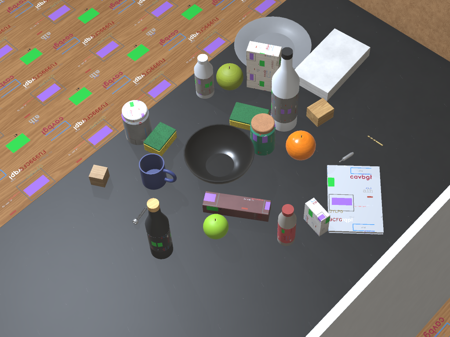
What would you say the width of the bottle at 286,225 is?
0.05 m, roughly.
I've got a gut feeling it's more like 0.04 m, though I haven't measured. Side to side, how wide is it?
Looks like 0.05 m.
